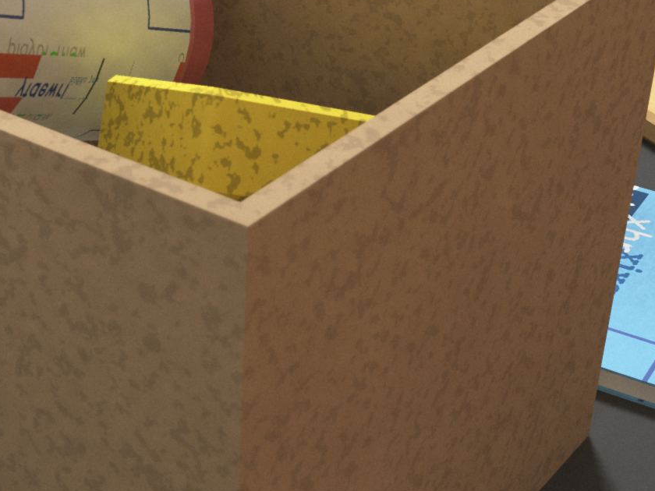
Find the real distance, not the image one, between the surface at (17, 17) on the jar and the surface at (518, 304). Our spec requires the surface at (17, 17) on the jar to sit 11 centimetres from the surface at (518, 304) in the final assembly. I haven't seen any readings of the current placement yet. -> 15.2 centimetres
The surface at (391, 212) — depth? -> 33.6 centimetres
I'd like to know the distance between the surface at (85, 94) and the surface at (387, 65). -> 10.3 centimetres
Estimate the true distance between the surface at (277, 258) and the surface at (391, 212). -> 4.4 centimetres
